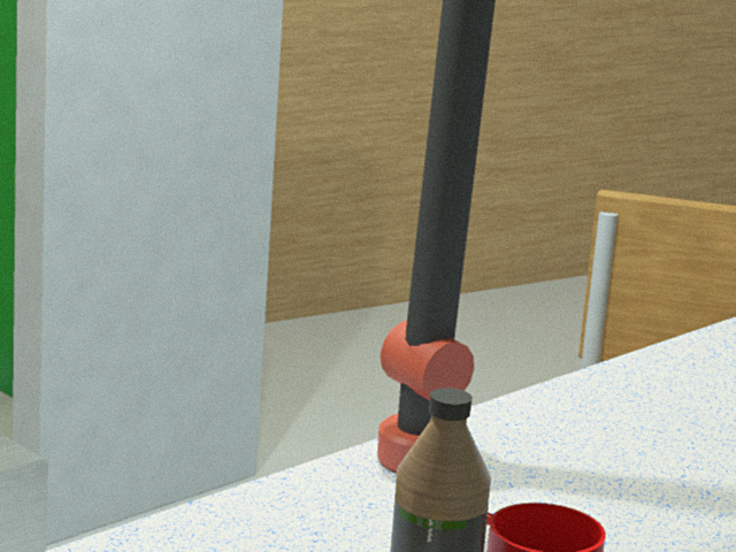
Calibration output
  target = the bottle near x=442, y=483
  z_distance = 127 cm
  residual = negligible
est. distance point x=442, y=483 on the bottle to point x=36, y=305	200 cm.
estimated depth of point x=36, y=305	316 cm.
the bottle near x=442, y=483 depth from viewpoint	127 cm.
